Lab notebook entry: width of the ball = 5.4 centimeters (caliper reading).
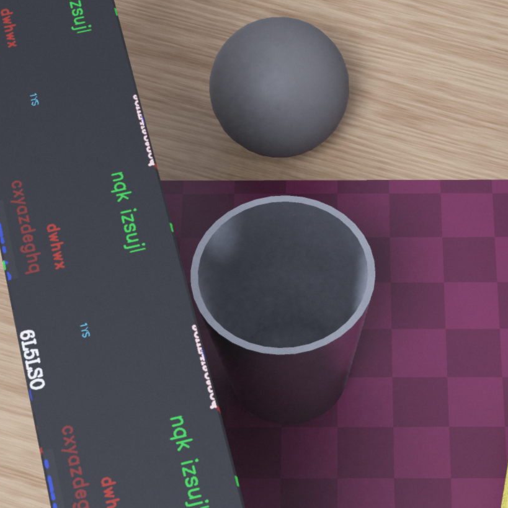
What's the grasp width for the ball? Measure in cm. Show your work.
Actual size ≈ 5.4 cm (your figure)
No estimate is needed, so the answer is 5.4 cm.
